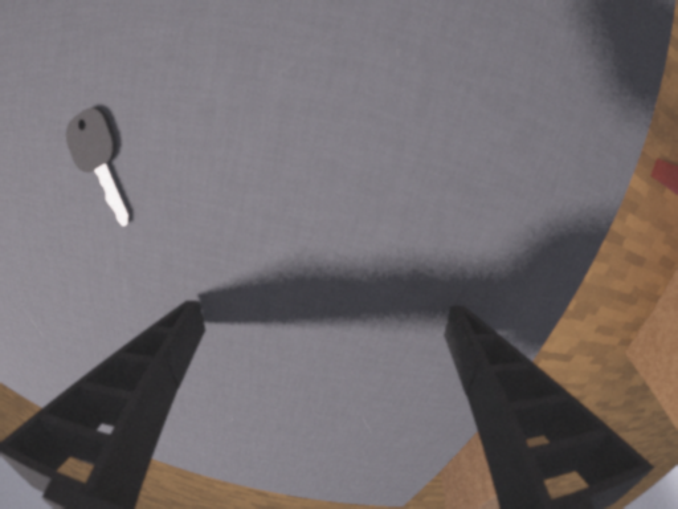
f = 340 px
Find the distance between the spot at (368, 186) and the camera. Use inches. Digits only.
3.9
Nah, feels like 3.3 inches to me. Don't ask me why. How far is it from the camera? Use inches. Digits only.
3.9
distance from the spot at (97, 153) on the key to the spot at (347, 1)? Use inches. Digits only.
3.6
